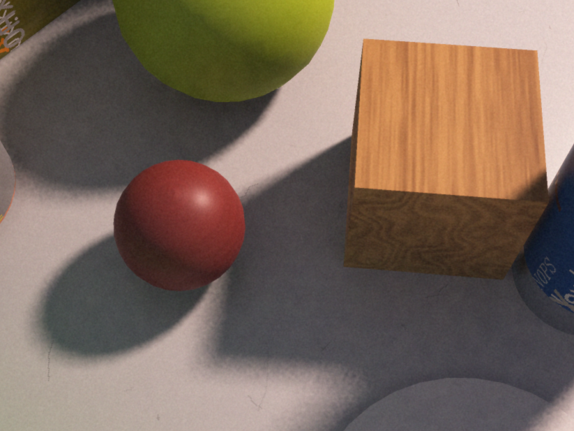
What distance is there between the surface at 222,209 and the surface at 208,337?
1.7 in
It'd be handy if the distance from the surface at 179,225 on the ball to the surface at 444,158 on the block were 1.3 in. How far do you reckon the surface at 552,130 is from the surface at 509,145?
2.9 in
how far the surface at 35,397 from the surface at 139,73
4.8 in
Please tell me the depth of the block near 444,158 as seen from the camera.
8.5 in
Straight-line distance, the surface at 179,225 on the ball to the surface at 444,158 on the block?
3 in
